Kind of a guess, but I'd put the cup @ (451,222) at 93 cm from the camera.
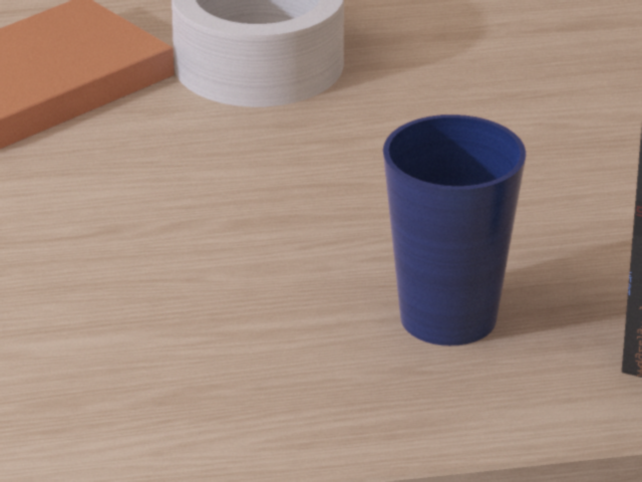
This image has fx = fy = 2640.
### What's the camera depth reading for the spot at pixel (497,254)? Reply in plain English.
The spot at pixel (497,254) has a depth from the camera of 133 cm.

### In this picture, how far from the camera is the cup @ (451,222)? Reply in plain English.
The cup @ (451,222) sits 130 cm from the camera.

